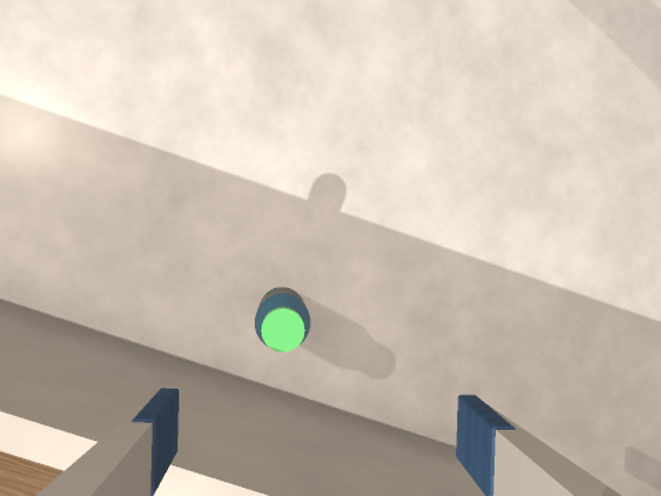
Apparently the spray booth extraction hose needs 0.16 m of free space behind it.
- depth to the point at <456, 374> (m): 0.5
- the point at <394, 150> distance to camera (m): 0.5
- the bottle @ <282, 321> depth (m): 0.35
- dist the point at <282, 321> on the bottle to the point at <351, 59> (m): 0.28
